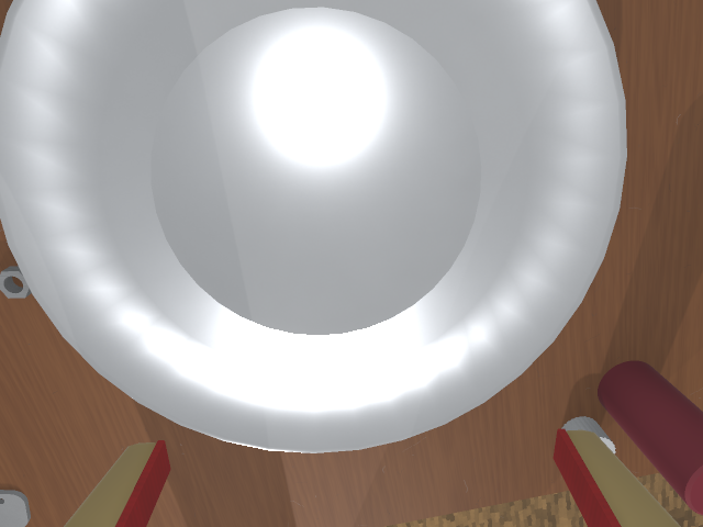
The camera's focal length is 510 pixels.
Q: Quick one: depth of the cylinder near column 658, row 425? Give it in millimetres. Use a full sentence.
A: The distance from the camera to the cylinder near column 658, row 425 is 226 millimeters.
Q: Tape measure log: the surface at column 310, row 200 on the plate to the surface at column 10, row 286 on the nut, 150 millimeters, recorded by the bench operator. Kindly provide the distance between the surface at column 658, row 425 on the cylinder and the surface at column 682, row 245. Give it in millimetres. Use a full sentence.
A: Going straight from the surface at column 658, row 425 on the cylinder to the surface at column 682, row 245 covers 92 millimeters.
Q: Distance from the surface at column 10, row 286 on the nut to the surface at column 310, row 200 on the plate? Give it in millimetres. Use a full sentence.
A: Between the surface at column 310, row 200 on the plate and the surface at column 10, row 286 on the nut, the distance is 150 millimeters.
